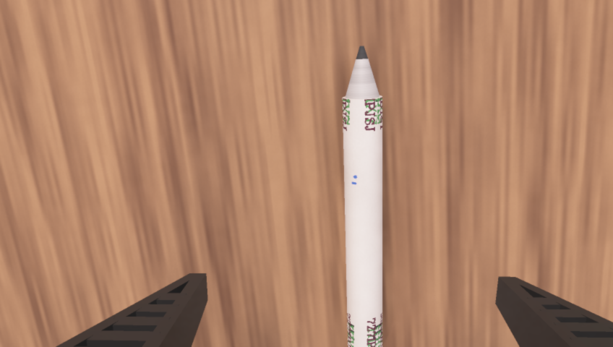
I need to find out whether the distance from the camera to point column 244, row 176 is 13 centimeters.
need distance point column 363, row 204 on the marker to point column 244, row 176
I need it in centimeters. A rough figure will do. 5
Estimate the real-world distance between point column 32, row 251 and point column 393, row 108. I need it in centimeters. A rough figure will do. 18
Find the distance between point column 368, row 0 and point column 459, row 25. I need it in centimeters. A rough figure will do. 4
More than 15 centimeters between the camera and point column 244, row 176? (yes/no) yes
